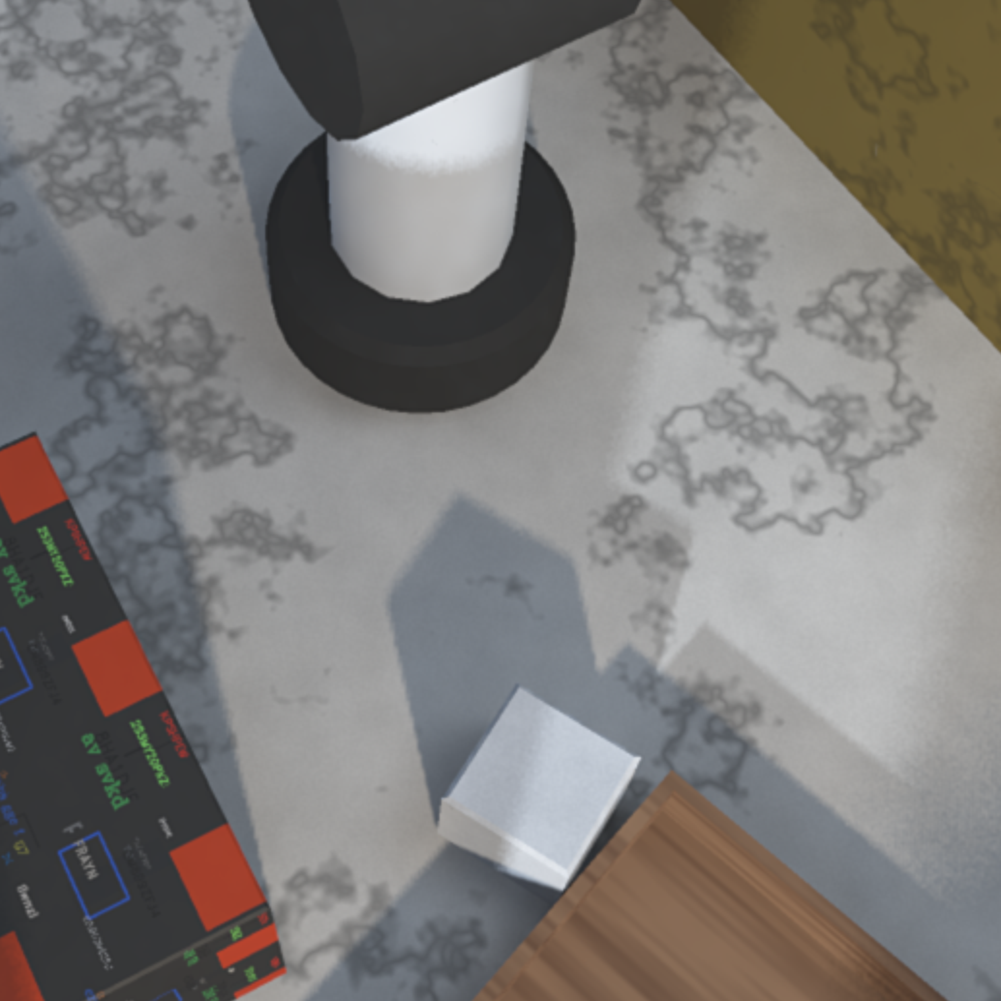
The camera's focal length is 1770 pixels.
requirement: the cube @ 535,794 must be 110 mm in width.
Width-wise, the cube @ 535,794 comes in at 36 mm.
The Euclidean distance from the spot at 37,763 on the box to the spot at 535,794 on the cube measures 118 mm.
